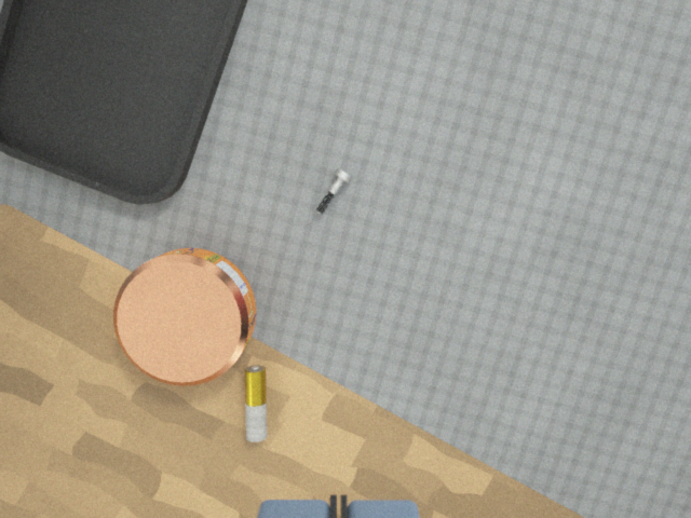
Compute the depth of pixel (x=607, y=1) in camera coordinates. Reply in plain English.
It's about 13.2 in away.
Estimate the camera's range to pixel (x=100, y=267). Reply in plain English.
It's roughly 14.5 in from the lens.
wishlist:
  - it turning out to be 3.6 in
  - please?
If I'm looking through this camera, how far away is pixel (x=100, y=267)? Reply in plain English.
The camera is 14.5 in from pixel (x=100, y=267).
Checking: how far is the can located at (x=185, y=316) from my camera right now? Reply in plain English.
13.2 in or so.
